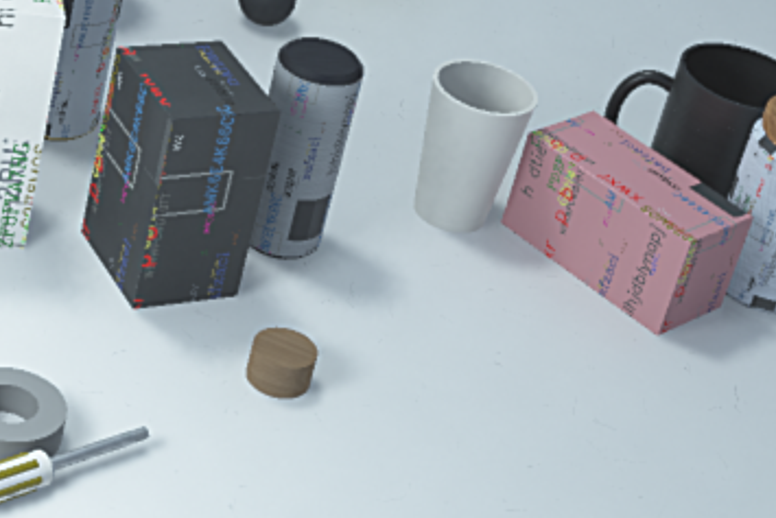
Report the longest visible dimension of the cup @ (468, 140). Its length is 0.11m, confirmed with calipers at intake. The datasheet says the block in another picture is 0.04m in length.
0.11m
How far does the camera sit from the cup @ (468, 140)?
1.44m
